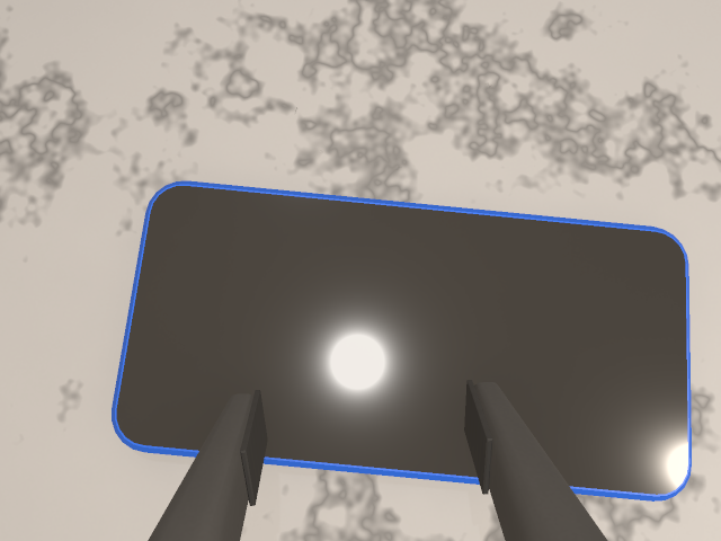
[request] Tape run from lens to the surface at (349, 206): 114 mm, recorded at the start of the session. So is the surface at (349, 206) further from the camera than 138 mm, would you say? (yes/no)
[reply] No.
